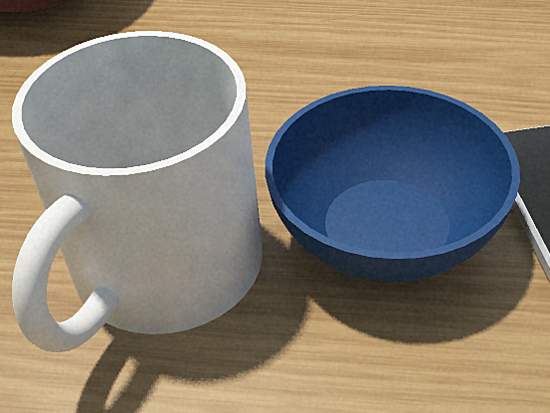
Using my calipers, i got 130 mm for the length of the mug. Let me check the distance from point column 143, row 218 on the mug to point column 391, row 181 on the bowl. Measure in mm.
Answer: About 154 mm.
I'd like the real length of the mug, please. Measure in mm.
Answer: 130 mm.
